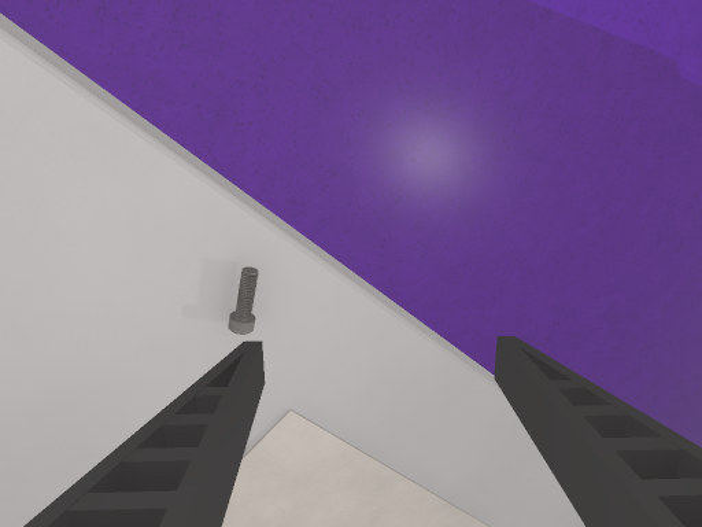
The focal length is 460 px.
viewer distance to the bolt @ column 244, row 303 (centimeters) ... 16
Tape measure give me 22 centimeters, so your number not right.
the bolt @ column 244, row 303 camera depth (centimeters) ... 22
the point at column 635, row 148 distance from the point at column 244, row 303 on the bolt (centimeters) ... 186
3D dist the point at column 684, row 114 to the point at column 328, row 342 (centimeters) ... 199
